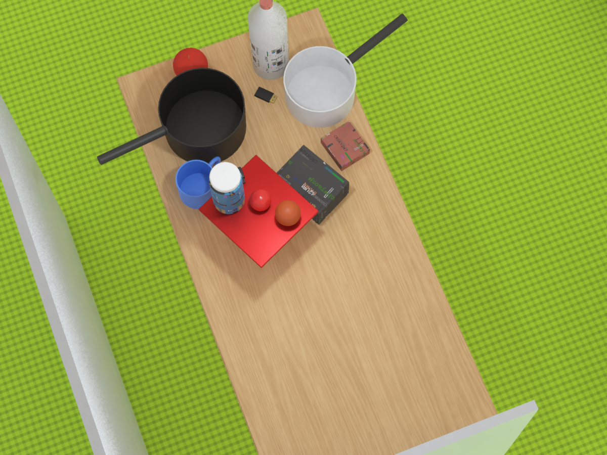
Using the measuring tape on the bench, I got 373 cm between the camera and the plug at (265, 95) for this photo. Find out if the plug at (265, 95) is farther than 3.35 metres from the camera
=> Yes.
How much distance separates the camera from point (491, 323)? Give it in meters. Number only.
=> 4.41
